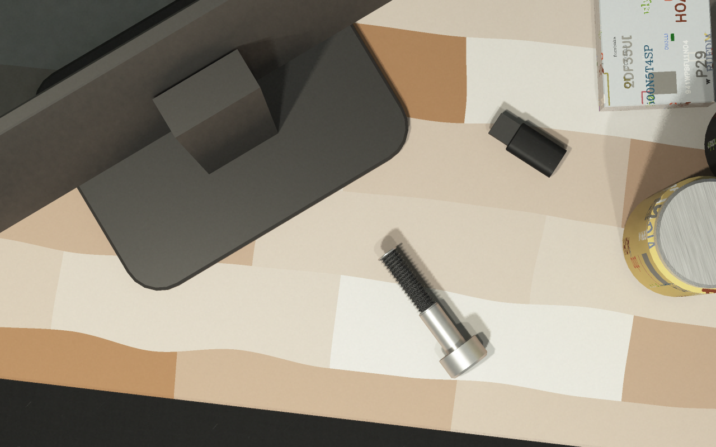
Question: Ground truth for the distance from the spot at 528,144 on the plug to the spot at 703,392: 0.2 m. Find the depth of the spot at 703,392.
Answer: 1.38 m.

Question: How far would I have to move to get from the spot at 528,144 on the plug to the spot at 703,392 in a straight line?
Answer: 0.2 m.

